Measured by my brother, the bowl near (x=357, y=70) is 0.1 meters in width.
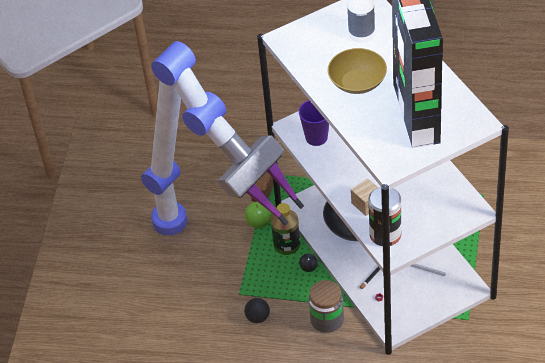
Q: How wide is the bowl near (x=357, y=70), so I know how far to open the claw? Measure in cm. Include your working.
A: Real span = 10.0 cm (given)
No estimate is needed, so the answer is 10.0 cm.
